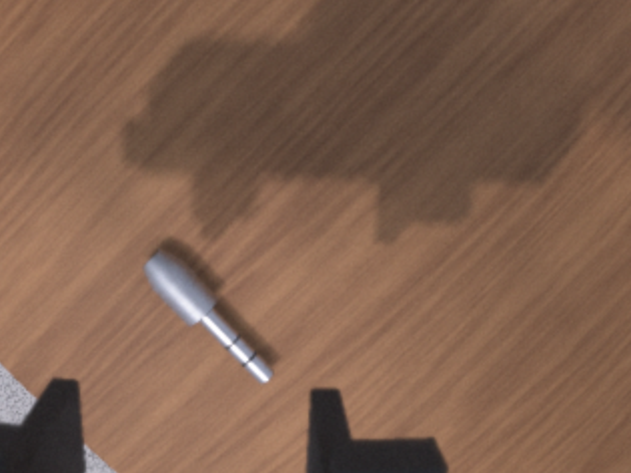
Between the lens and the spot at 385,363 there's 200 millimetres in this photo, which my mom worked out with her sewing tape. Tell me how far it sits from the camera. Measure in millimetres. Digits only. 200
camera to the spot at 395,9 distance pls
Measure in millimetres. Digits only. 182
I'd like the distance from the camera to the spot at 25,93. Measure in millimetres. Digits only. 178
